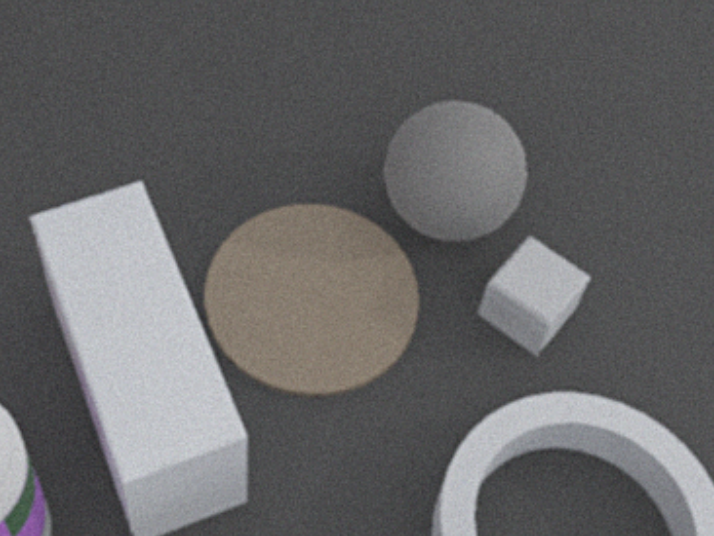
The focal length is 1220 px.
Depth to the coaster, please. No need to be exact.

About 49 cm.

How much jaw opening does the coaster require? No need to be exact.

9 cm or so.

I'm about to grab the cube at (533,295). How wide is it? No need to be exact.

Something like 3 cm.

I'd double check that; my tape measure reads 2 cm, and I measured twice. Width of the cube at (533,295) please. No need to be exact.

2 cm wide.

